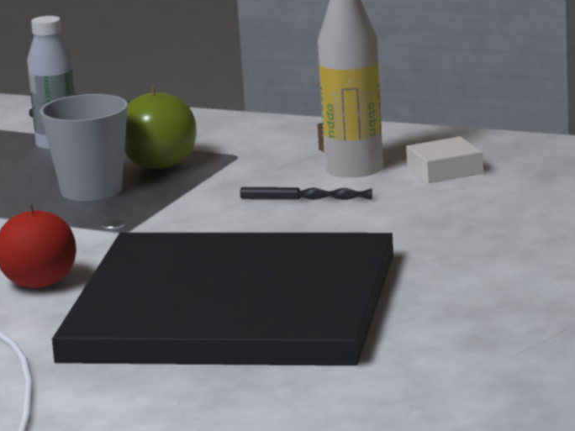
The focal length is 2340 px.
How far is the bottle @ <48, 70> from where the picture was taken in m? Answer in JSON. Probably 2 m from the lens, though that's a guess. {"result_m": 2.48}
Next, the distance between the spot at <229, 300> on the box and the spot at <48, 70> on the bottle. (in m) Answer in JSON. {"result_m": 0.55}
